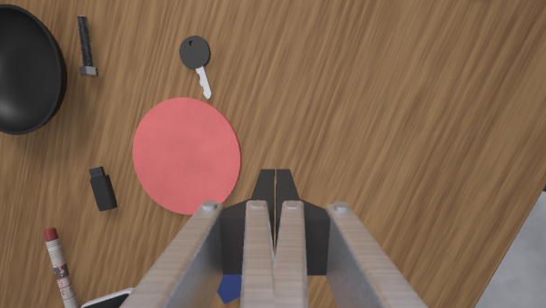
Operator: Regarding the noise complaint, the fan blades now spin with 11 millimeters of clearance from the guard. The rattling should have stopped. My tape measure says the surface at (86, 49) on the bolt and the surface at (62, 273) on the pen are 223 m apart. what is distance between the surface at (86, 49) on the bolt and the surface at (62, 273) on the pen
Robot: Roughly 223 millimeters. The 223 m figure must have the wrong number or unit.
